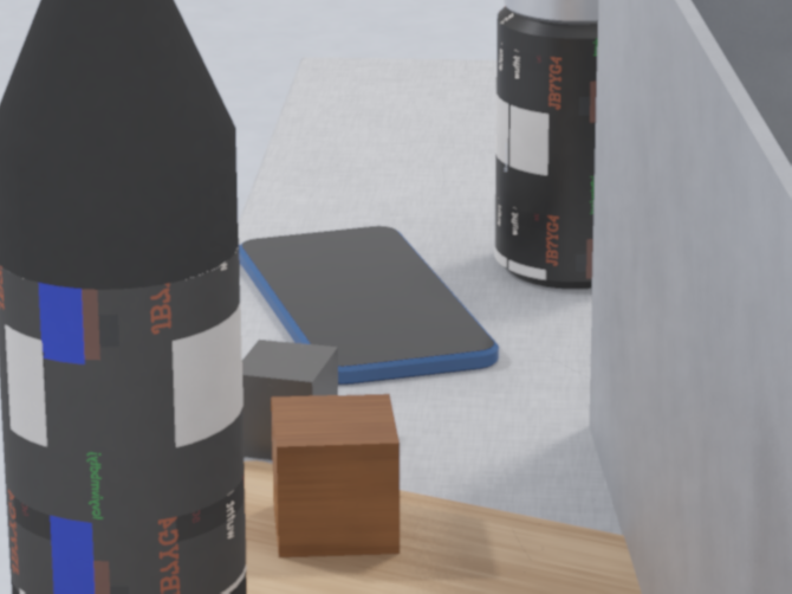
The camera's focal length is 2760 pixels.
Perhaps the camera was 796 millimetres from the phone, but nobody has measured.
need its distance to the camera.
Approximately 1186 millimetres.
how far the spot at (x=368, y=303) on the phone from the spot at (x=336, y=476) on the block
Straight line: 227 millimetres.
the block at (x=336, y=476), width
About 44 millimetres across.
